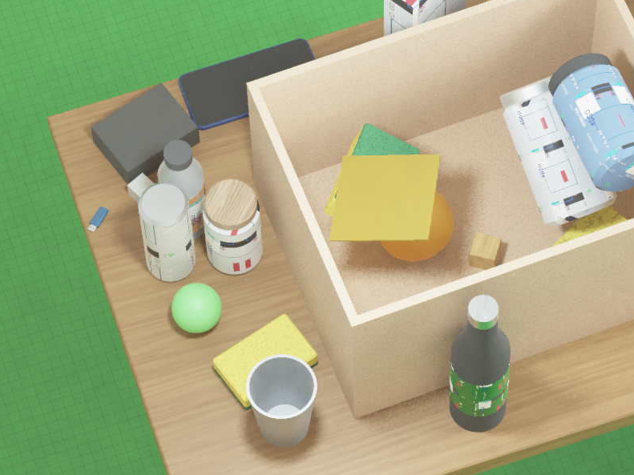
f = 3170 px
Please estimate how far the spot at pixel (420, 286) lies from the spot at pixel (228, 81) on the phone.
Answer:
0.33 m
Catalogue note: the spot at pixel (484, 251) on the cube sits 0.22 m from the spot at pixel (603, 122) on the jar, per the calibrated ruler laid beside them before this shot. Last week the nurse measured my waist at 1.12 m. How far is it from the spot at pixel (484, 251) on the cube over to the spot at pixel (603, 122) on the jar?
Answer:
0.22 m
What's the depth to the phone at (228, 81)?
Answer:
3.34 m
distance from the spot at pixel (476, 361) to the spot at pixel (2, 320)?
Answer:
1.25 m
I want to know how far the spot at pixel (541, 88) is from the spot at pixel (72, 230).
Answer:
1.18 m
